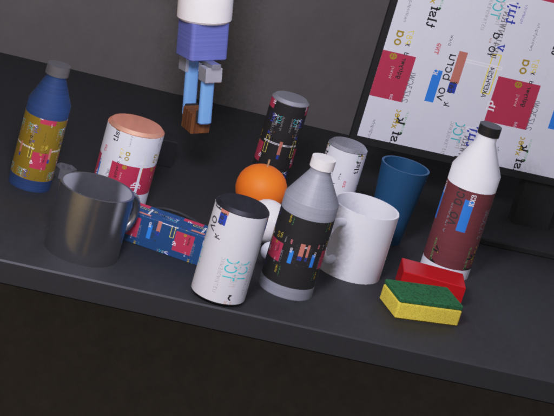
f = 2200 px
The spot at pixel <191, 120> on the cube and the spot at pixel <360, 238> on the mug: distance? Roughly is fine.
0.3 m.

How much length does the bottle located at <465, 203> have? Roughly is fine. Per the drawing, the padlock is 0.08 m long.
0.2 m.

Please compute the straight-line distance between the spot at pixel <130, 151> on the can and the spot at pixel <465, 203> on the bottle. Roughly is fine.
0.4 m.

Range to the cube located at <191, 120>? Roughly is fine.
2.9 m.

